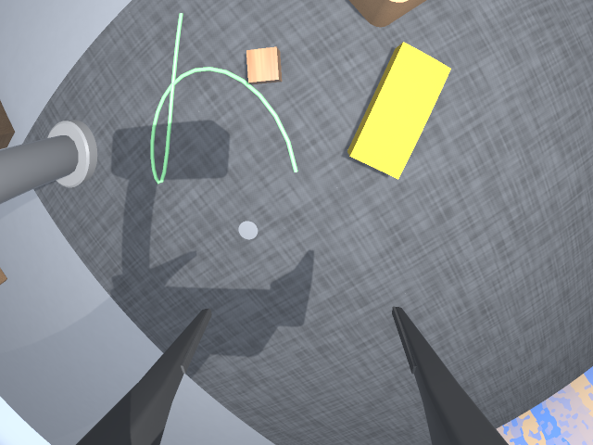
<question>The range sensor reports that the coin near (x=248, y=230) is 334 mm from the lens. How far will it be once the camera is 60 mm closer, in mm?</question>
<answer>274 mm</answer>
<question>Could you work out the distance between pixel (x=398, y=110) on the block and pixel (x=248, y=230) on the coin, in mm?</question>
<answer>192 mm</answer>
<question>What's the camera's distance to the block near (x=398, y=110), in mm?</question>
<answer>250 mm</answer>
